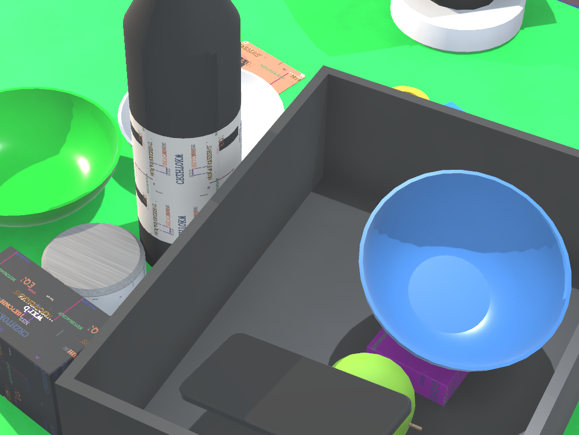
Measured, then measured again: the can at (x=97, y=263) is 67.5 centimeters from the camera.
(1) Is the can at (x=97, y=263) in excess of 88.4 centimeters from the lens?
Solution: nope
